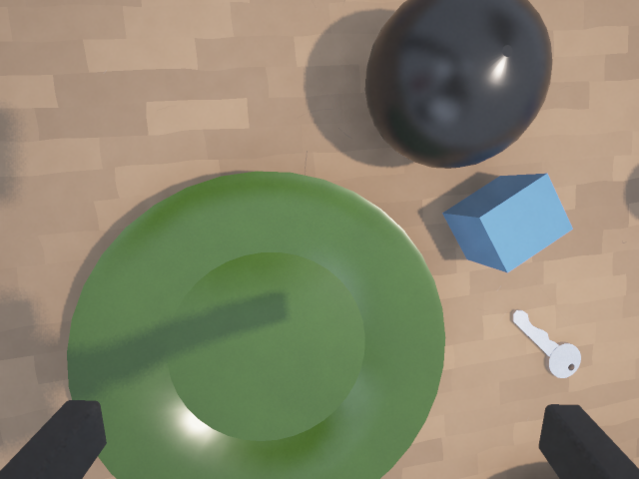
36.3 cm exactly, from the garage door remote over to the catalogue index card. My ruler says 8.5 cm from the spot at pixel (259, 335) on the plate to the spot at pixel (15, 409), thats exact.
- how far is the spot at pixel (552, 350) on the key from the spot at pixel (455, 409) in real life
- 4.8 cm
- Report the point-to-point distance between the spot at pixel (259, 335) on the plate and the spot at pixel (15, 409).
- 8.5 cm
